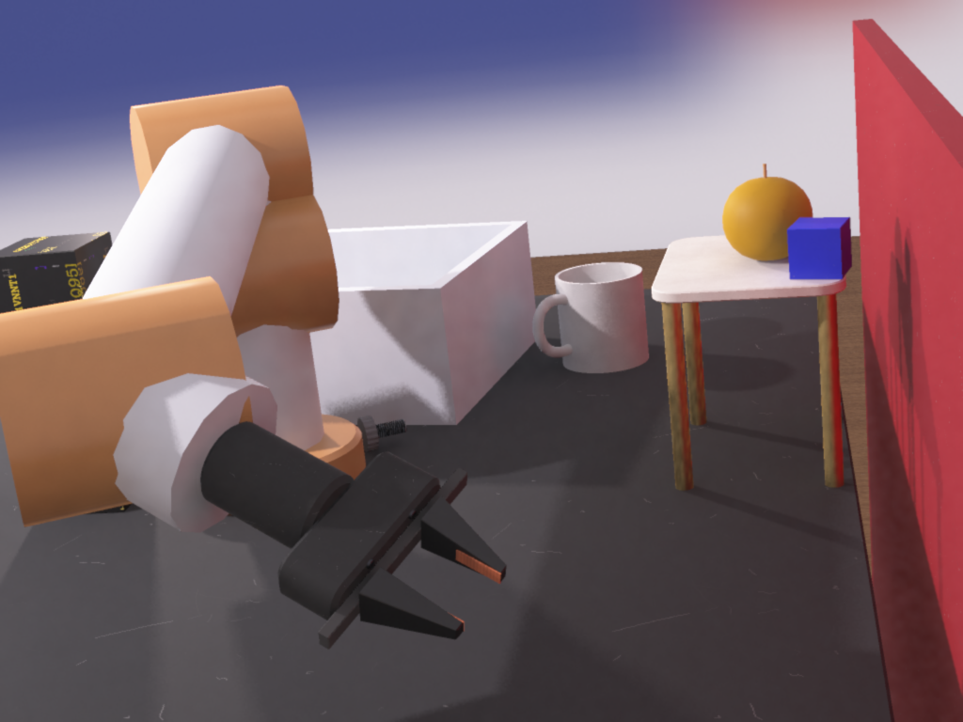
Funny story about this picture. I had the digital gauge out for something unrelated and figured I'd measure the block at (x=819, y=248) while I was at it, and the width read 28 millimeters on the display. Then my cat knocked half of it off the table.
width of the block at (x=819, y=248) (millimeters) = 28
